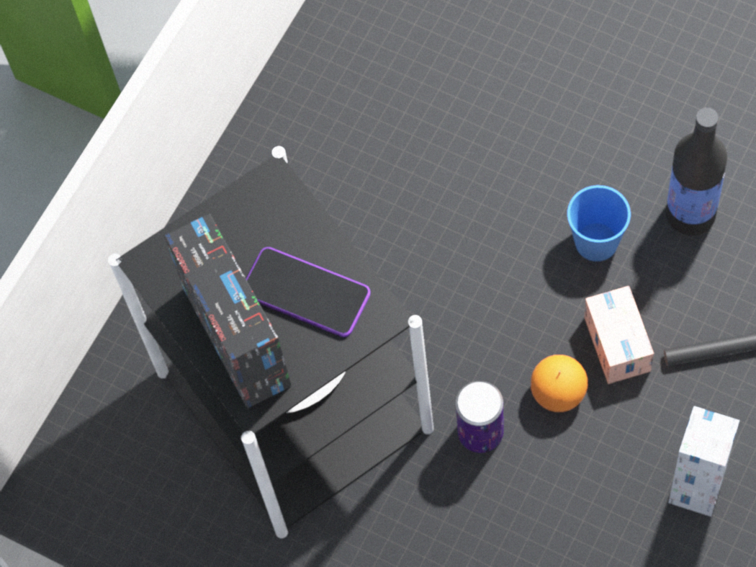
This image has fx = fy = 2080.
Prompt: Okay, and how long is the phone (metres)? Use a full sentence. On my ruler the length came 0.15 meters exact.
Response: The overall length of the phone works out to 0.15 meters.

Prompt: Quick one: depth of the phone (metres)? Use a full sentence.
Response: The camera sees the phone at a depth of 2.6 meters.

